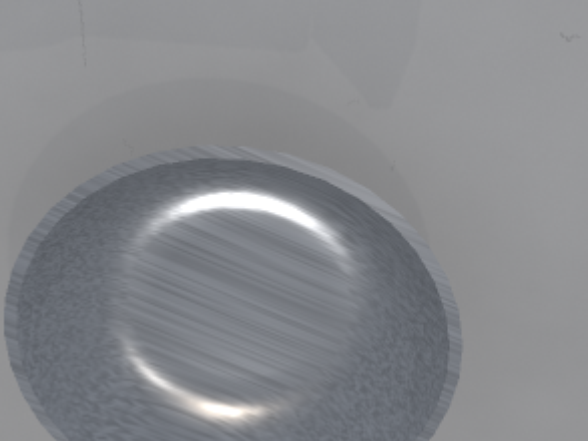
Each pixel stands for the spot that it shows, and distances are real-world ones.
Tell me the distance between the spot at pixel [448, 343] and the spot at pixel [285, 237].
4.6 centimeters
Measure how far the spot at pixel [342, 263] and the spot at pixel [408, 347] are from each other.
2.7 centimeters
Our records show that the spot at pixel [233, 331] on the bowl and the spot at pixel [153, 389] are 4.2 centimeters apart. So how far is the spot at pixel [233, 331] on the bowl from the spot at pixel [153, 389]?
4.2 centimeters
